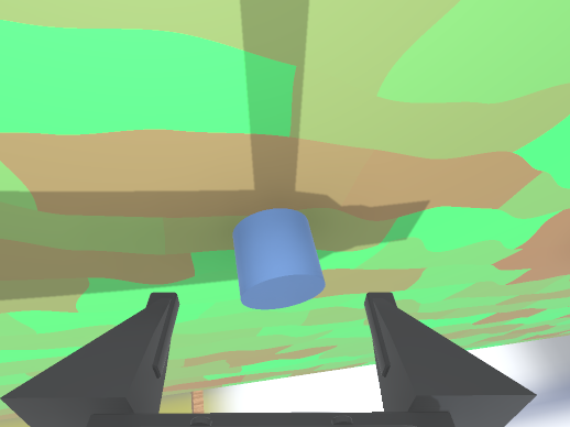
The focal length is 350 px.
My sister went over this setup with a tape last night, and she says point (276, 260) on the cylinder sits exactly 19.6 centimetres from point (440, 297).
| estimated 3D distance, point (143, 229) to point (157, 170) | 3.1 centimetres. |
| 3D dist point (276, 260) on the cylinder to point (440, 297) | 19.6 centimetres. |
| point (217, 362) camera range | 29.6 centimetres. |
